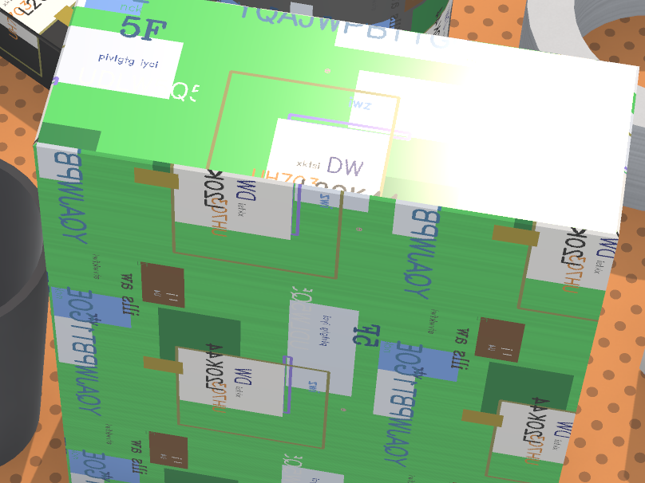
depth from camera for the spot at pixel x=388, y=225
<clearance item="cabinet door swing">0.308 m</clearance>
0.639 m
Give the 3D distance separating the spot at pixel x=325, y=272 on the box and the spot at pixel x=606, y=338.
0.21 m
